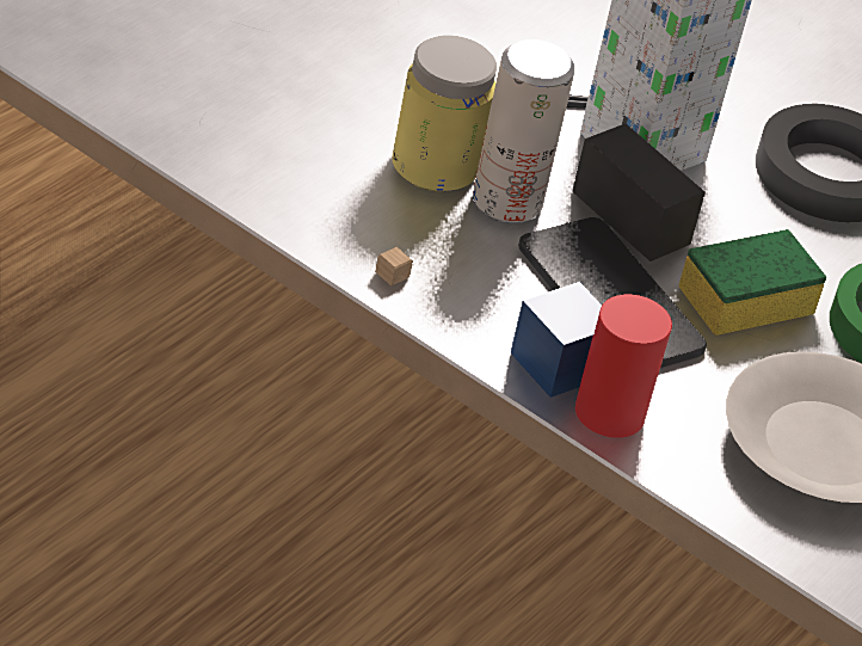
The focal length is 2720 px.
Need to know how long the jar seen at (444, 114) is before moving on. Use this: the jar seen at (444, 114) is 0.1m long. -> 0.1m
